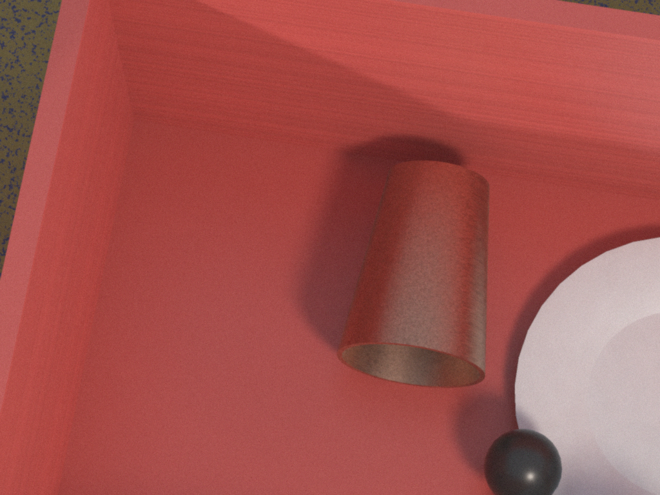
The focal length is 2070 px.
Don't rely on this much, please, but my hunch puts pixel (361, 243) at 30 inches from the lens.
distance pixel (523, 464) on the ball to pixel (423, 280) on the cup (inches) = 4.4
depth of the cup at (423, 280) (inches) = 44.1
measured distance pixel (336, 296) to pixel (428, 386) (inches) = 3
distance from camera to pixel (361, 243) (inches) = 47.6
